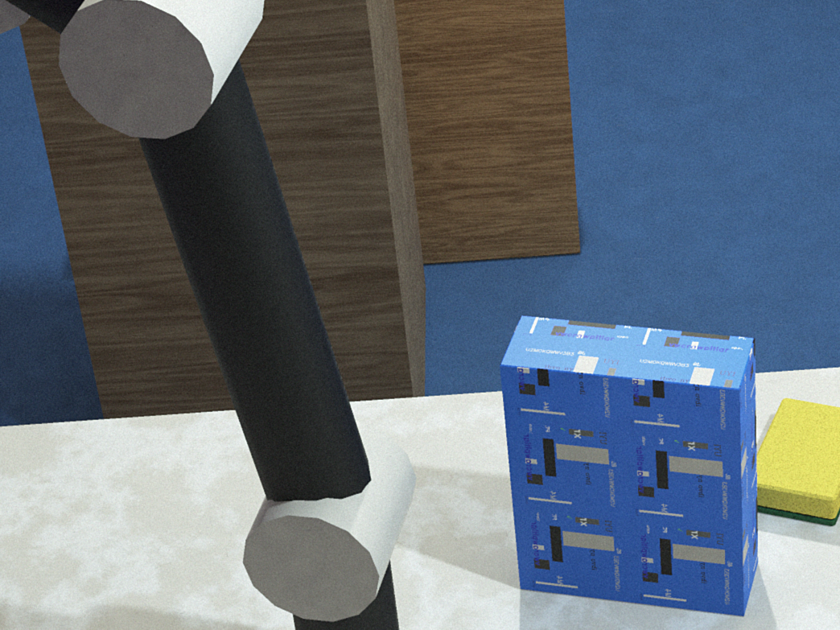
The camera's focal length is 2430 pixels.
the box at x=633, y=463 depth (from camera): 1.66 metres.
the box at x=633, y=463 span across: 0.17 metres.
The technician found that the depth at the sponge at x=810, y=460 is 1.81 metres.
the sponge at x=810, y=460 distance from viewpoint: 1.81 metres.
